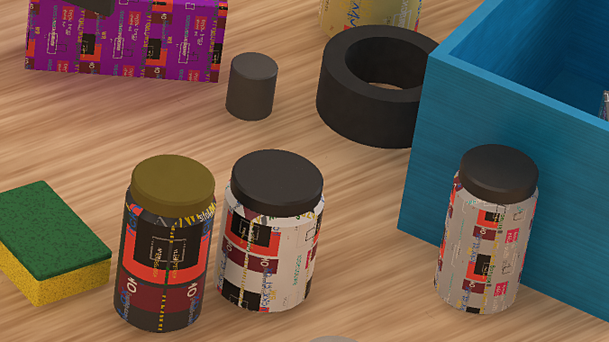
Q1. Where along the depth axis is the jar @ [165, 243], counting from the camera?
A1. About 2.3 m.

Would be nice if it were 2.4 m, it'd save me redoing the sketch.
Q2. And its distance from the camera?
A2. About 2.3 m.

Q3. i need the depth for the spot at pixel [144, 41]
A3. About 2.59 m.

